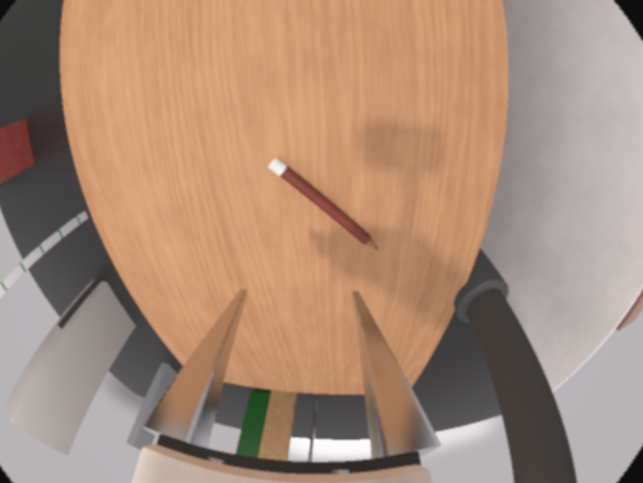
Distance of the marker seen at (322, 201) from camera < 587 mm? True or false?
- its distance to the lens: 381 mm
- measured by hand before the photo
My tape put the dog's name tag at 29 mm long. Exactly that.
true
